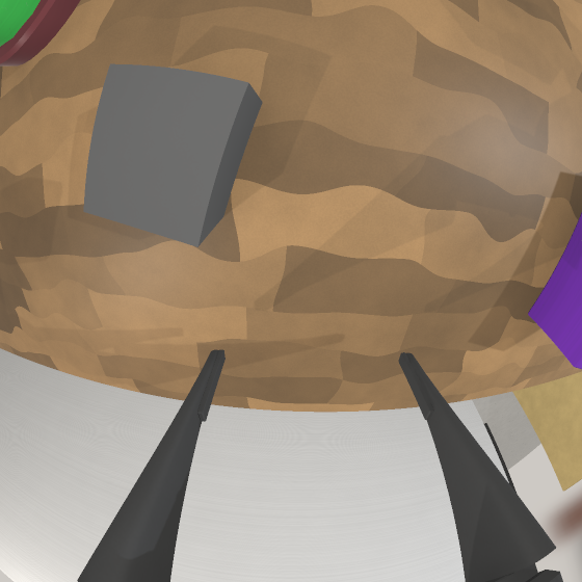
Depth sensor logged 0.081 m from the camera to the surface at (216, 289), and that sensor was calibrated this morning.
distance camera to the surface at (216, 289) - 0.081 m.
